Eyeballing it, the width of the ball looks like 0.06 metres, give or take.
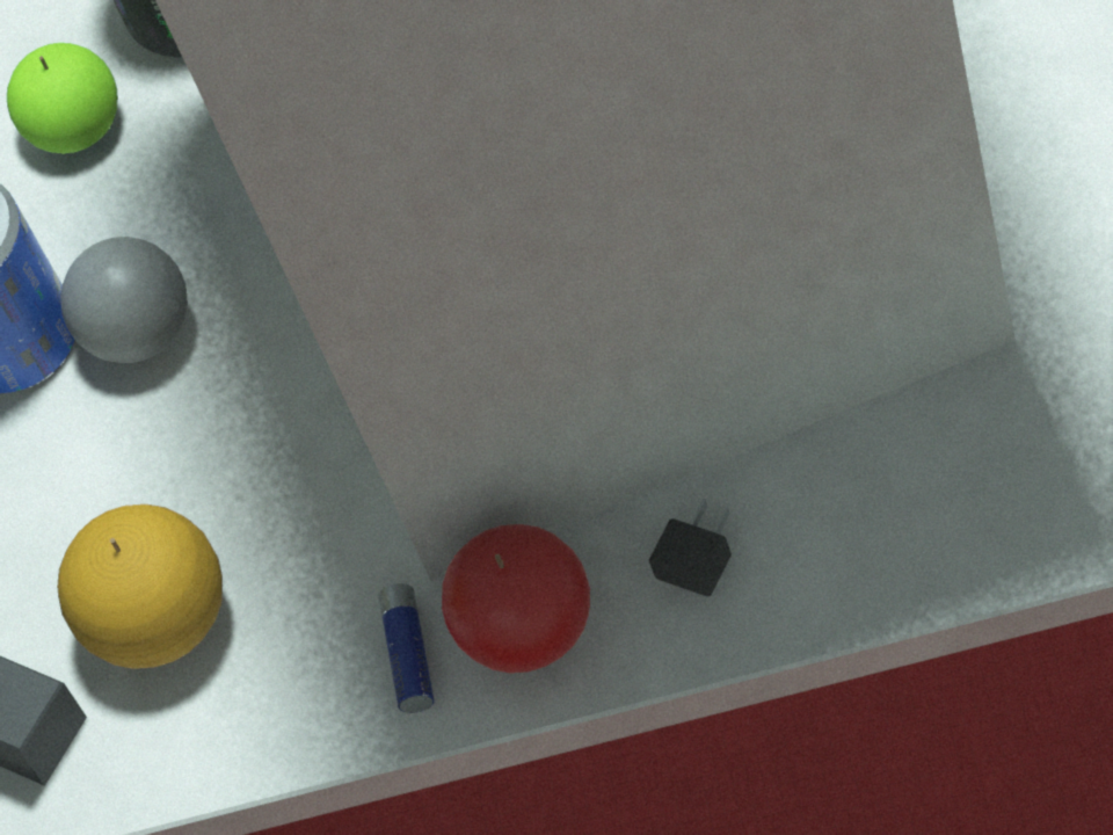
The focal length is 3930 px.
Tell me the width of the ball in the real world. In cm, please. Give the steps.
Distance from the camera ≈ 205.9 cm
Edge pixels: (60, 299), (187, 299)
Apparent size = 187 − 60 = 127 px
Real size = distance from the camera × apparent size / focal length = 205.9 × 127 / 3930 = 6.7 cm
